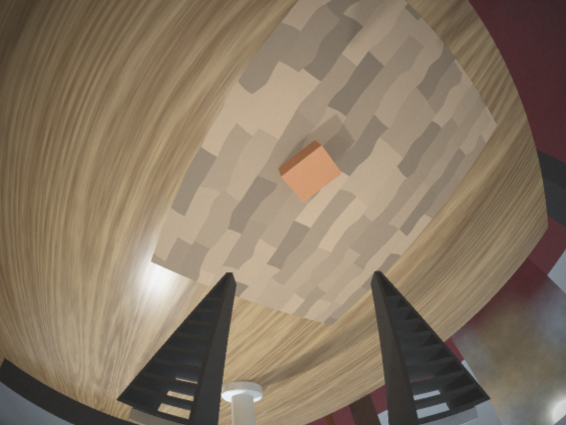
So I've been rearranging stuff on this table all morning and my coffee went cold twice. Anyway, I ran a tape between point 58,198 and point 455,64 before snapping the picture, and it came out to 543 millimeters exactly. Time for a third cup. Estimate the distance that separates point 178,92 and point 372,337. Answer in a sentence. The Euclidean distance from point 178,92 to point 372,337 measures 550 millimeters.
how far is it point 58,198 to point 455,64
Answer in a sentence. The straight-line distance between point 58,198 and point 455,64 is 543 millimeters.
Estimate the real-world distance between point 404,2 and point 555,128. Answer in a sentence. The direct distance between point 404,2 and point 555,128 works out to 2630 millimeters.
